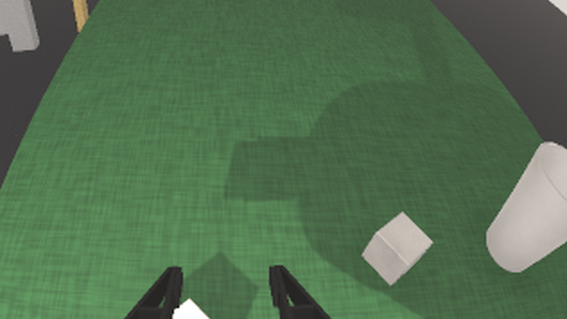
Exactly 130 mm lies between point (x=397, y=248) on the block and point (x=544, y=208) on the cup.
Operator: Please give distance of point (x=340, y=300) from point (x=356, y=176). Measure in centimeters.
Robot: About 13.1 cm.
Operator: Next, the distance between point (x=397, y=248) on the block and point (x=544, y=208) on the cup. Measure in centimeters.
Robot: 13 cm.
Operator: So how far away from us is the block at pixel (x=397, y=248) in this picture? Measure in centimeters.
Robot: About 27.7 cm.
